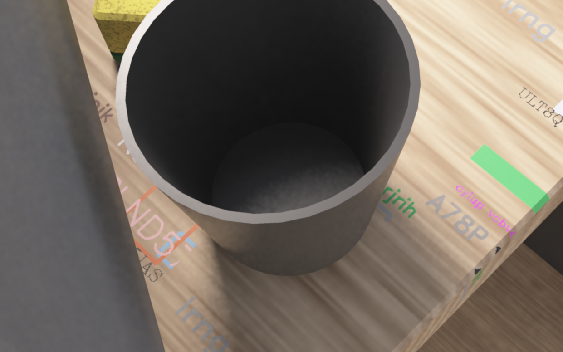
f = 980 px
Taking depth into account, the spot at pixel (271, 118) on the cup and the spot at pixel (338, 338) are 8.8 cm apart.
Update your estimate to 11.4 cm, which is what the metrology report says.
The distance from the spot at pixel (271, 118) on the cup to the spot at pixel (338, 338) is 11.4 cm.
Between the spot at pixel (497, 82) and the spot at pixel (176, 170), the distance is 17.5 cm.
